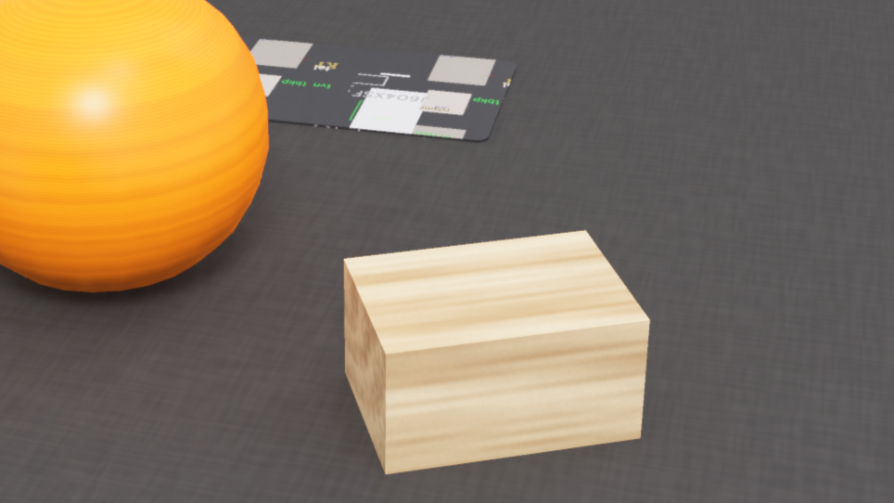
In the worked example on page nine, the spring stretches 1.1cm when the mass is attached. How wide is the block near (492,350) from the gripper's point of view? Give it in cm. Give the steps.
Distance ≈ 34.0 cm
Edges: (485, 242), (510, 456)
Size in pixels = √((510 − 485)² + (456 − 242)²) = 215 px
Focal length ≈ 1720 px
Real size = distance × size in pixels ÷ focal length = 34.0 × 215 ÷ 1720 = 4.2 cm
